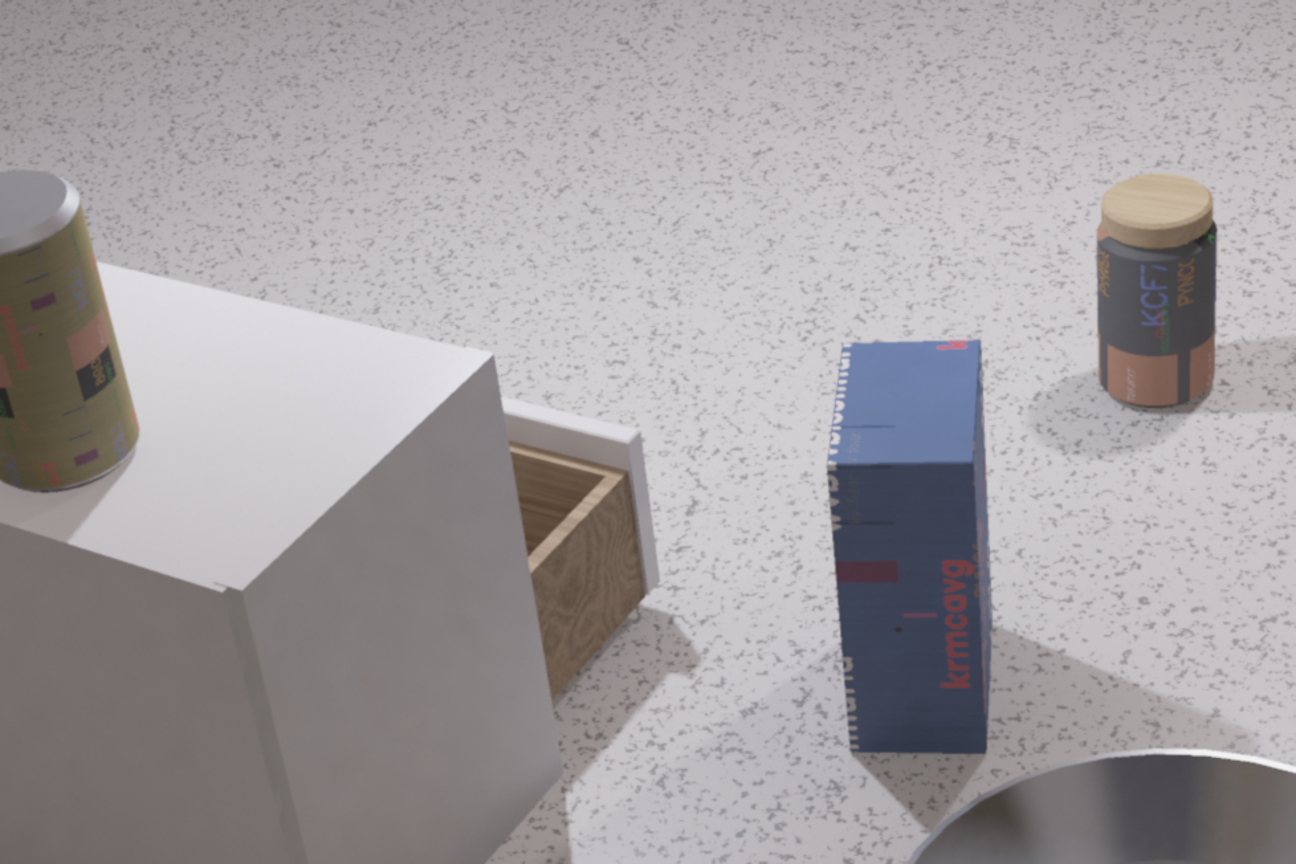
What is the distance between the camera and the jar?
1402 millimeters
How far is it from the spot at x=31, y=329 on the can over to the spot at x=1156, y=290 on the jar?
642 millimeters
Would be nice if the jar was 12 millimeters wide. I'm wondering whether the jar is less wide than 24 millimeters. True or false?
false
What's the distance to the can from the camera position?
1072 millimeters
